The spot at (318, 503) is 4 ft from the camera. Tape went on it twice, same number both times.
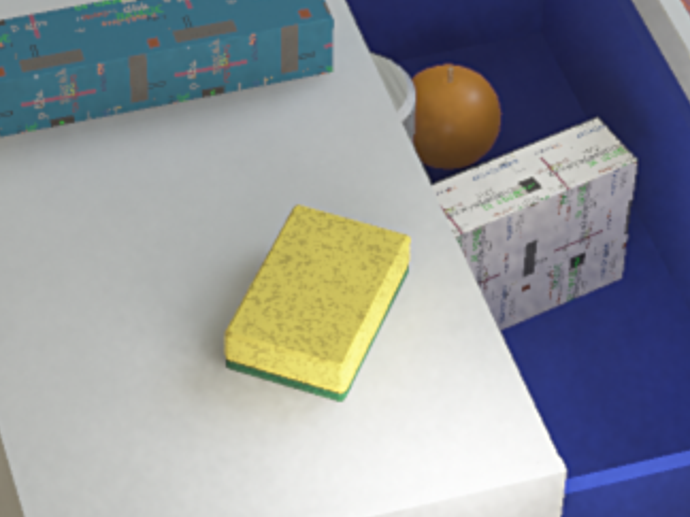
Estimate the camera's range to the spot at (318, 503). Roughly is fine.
4 ft.
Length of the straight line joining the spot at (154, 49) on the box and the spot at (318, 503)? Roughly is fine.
1 ft.
